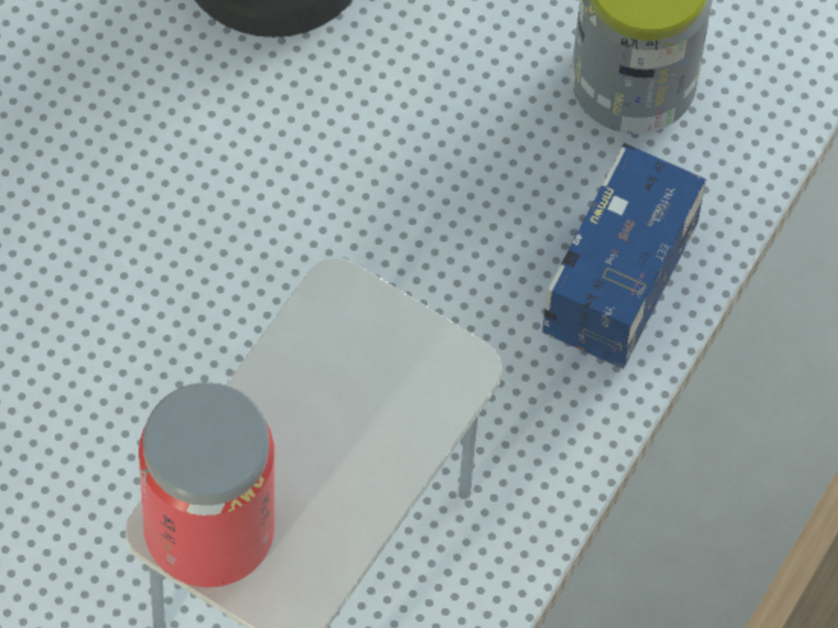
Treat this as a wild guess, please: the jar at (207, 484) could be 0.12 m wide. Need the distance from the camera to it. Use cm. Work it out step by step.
Actual span ≈ 8.0 cm
Endpoints: (140, 484), (274, 484)
Span in the image = 274 − 140 = 134 px
Focal length ≈ 4670 px
Distance from the camera = focal length × actual span ÷ span in the image = 4670 × 8.0 ÷ 134 = 278.8 cm
